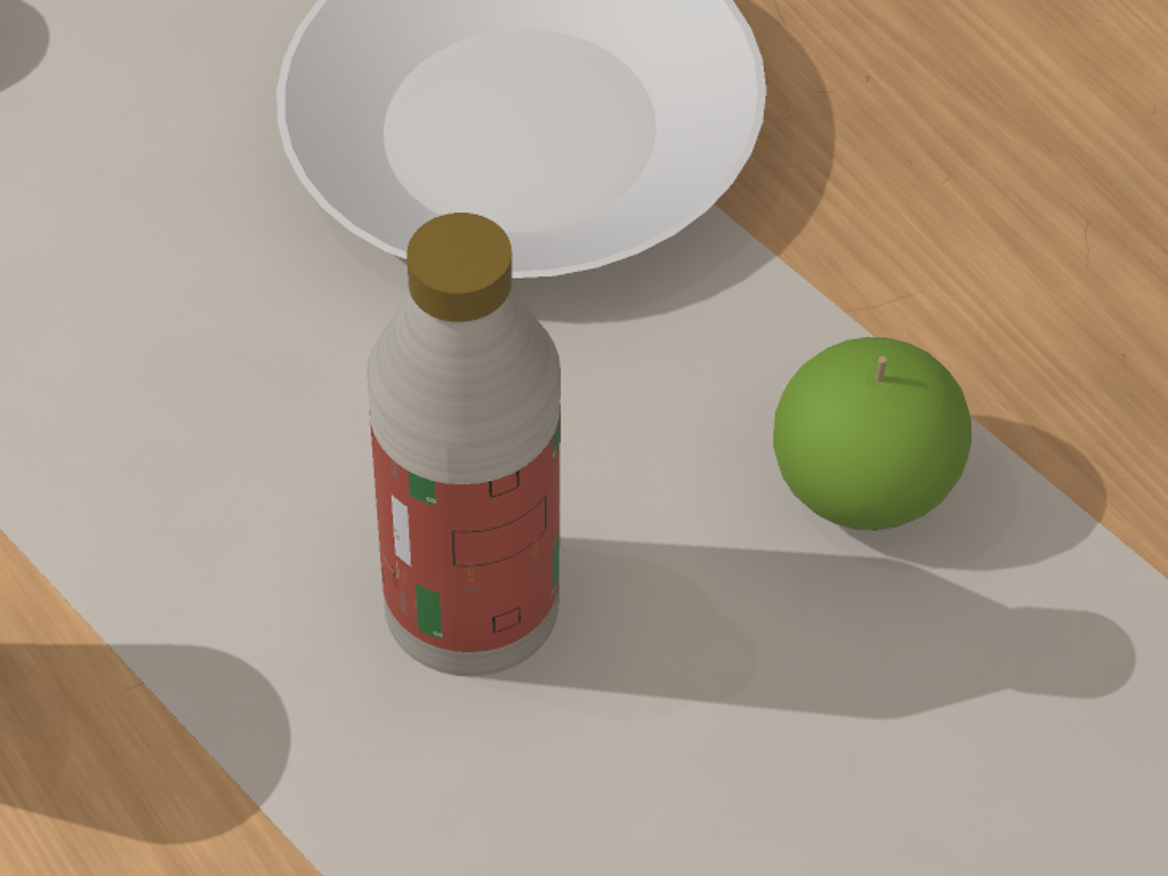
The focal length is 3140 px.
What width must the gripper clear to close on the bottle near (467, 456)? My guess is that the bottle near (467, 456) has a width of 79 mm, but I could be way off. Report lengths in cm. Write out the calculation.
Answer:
Depth ≈ 95.0 cm
Endpoints: (373, 444), (560, 444)
Span in pixels = 560 - 373 = 187 px
Physical span = depth * span in pixels / focal length = 95.0 * 187 / 3140 = 5.7 cm
